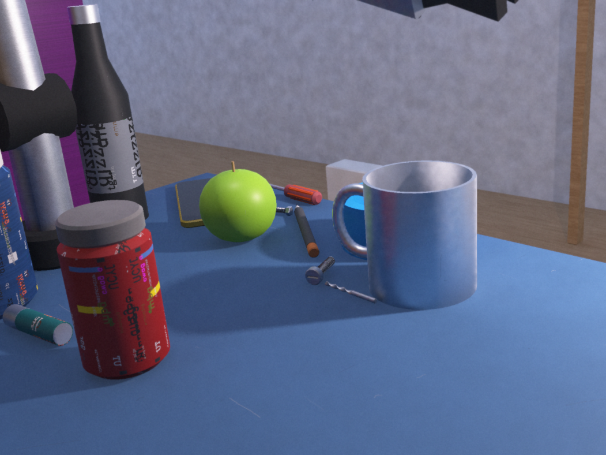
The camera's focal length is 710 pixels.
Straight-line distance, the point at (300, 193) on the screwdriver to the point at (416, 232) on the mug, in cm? That's roughly 30.5 centimeters.
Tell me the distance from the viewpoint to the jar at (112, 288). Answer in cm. 46.3 centimeters from the camera.
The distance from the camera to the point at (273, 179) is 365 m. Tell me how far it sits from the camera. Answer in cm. I think there's been a mix-up: it looks like 365 centimeters, not 365 m.
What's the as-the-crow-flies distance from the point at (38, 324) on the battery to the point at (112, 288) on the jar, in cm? Around 11.9 centimeters, point to point.
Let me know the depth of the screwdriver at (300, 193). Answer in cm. About 81.4 centimeters from the camera.
